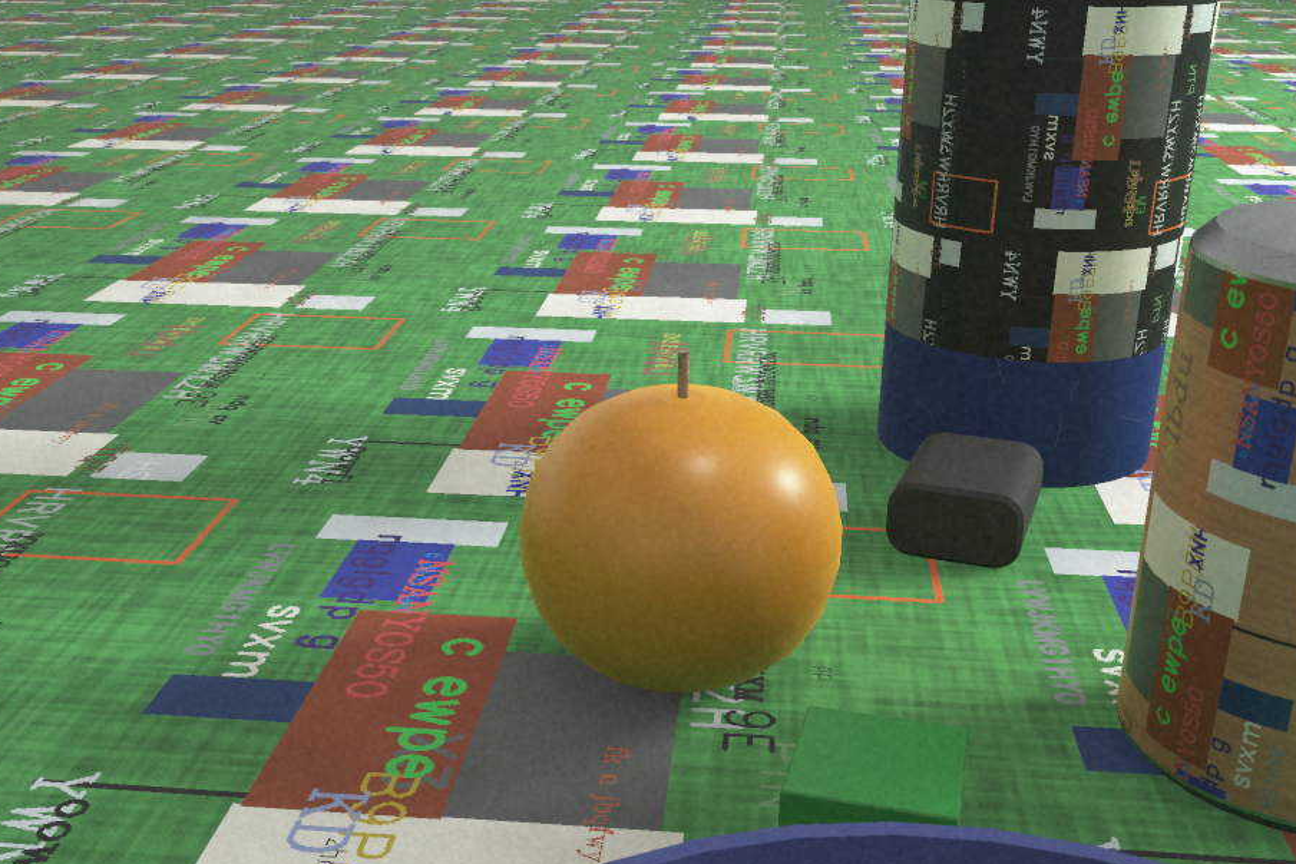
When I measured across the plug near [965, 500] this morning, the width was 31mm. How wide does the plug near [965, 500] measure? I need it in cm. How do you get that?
Actual size = 3.1 cm (as stated)
Answer: 3.1 cm
